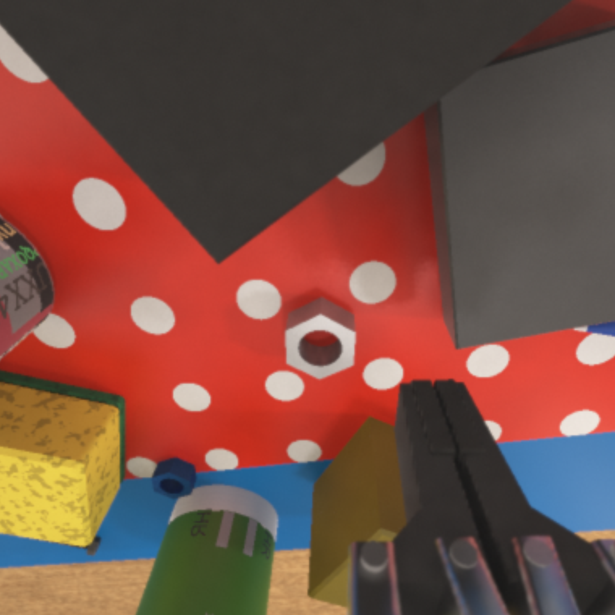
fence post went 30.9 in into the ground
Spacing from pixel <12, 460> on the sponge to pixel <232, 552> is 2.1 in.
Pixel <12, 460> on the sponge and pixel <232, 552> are 2.1 in apart.
